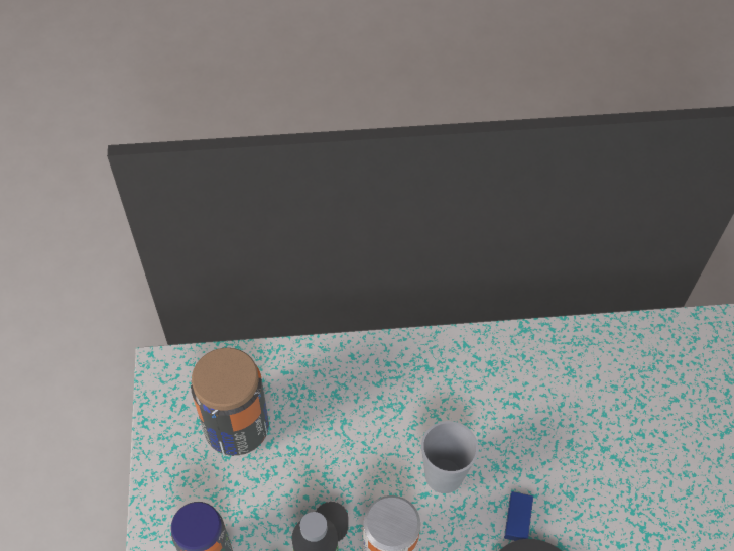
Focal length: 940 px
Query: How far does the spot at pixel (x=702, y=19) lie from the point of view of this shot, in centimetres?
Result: ~268.2 centimeters
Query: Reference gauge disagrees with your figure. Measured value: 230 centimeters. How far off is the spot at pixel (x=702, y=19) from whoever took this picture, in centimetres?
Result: 230 centimeters
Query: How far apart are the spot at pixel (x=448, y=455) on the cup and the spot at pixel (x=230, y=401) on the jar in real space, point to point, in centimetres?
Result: ~26.1 centimeters
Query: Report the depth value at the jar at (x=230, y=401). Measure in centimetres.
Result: ~97.1 centimeters
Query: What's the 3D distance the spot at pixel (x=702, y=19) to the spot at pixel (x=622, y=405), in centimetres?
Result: ~150.5 centimeters
